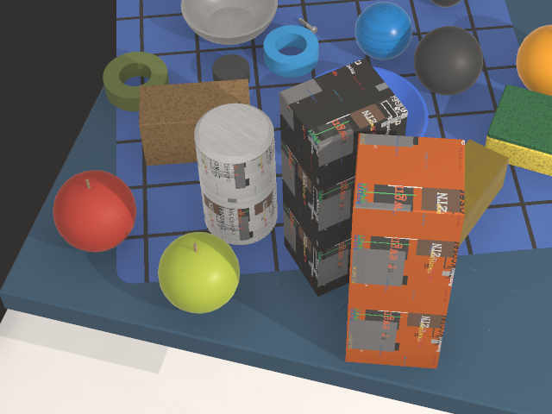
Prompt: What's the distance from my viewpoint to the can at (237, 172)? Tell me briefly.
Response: That's 0.914 metres.

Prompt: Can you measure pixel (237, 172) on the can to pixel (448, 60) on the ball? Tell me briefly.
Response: Roughly 0.262 metres.

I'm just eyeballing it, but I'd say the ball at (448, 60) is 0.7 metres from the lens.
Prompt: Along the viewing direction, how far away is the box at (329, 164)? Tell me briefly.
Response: About 0.827 metres from the camera.

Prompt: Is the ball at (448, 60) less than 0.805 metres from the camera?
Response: No.

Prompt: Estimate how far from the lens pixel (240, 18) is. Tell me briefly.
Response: About 1.171 metres from the camera.

